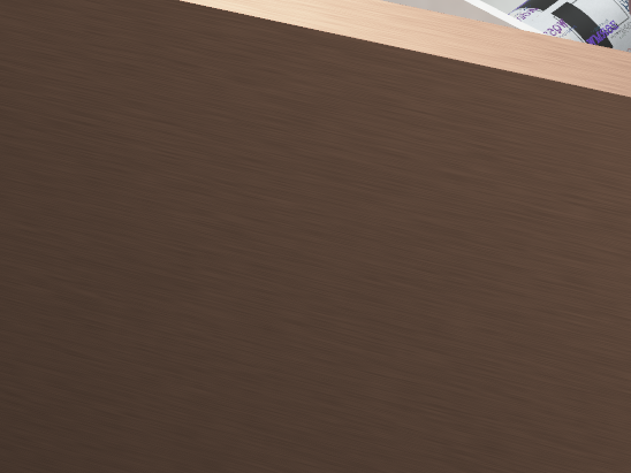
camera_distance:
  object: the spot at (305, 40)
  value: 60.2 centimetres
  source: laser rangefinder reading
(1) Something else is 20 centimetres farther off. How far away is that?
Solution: 80.2 centimetres
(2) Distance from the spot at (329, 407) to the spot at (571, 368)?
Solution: 7.7 centimetres
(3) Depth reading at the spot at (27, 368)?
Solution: 72.8 centimetres
